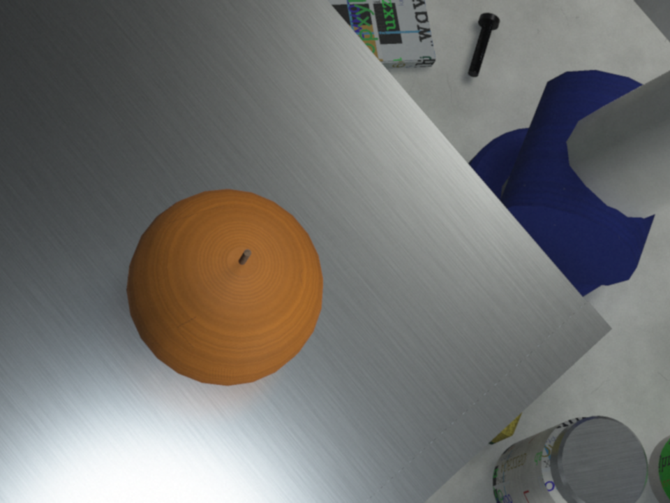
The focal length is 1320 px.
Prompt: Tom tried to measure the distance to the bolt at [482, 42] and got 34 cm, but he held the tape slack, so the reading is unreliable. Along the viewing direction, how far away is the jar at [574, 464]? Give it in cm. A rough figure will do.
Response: Maybe 76 cm.

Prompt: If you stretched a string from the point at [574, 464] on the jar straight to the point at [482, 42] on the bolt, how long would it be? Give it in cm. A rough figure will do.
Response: About 33 cm.

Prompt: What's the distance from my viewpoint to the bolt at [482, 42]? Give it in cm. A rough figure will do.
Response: Roughly 95 cm.

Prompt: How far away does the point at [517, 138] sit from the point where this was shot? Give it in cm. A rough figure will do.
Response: Somewhere near 90 cm.

